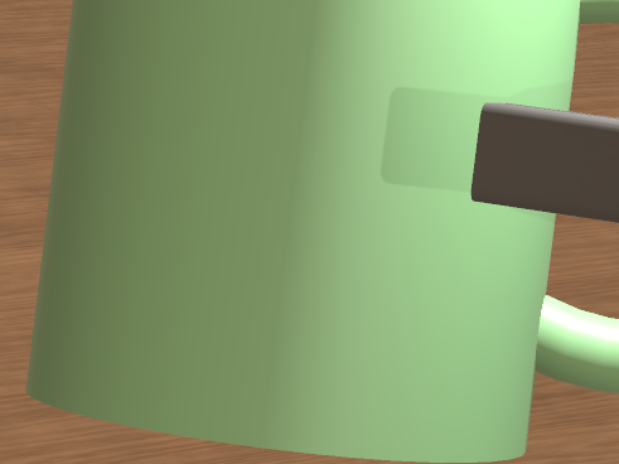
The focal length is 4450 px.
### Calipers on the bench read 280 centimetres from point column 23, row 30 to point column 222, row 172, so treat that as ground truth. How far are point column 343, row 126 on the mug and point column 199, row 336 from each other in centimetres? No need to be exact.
3 centimetres.

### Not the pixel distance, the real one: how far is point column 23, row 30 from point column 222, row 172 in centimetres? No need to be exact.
280 centimetres.

